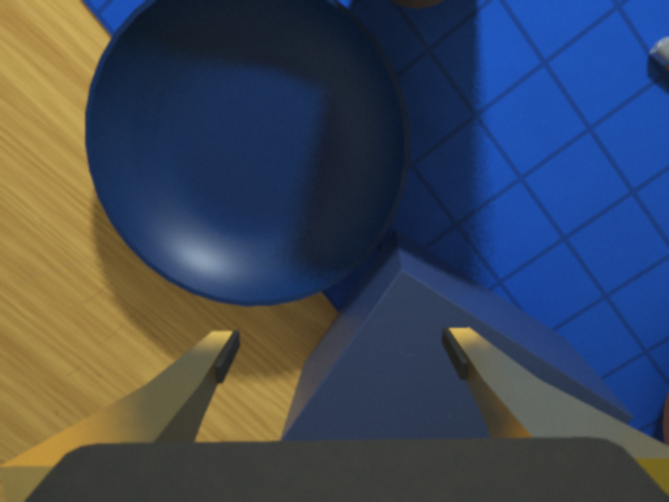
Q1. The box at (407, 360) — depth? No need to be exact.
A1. roughly 23 cm

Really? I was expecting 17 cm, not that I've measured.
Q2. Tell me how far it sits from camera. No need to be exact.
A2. roughly 23 cm

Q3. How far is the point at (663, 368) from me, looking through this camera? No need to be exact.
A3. roughly 30 cm

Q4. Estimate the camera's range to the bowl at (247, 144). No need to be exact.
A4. roughly 29 cm

